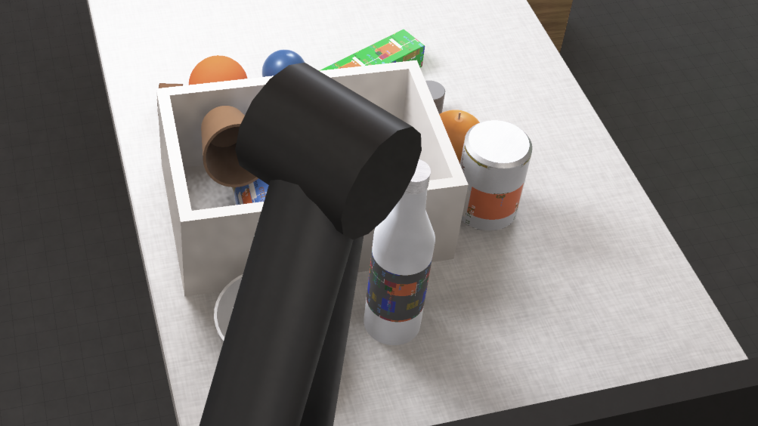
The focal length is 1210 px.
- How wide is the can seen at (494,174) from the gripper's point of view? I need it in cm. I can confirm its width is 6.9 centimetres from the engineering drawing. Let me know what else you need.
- 6.9 centimetres.
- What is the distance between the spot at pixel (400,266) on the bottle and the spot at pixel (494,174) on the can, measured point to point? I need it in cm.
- Approximately 19.7 centimetres.
